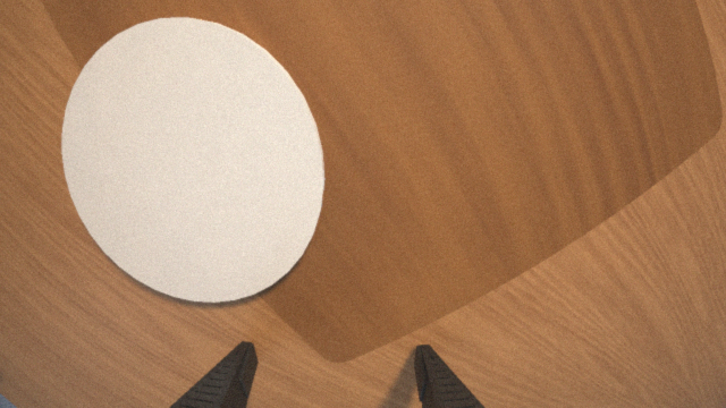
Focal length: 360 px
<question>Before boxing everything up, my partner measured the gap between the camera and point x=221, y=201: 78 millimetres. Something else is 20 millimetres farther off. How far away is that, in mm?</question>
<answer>98 millimetres</answer>
